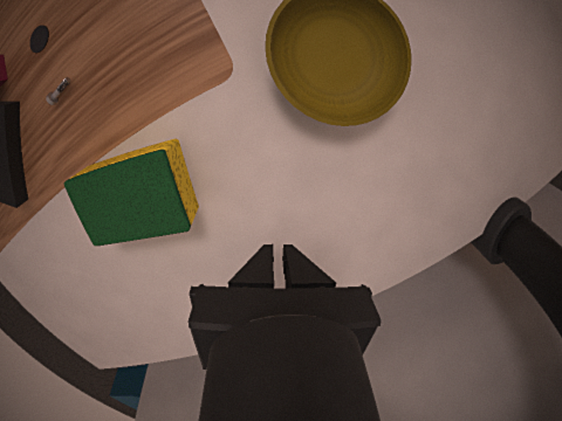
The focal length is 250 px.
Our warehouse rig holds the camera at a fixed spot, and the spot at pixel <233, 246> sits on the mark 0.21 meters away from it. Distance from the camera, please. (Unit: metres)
0.21 meters
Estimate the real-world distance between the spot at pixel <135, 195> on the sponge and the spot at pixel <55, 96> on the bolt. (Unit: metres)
Around 0.111 meters
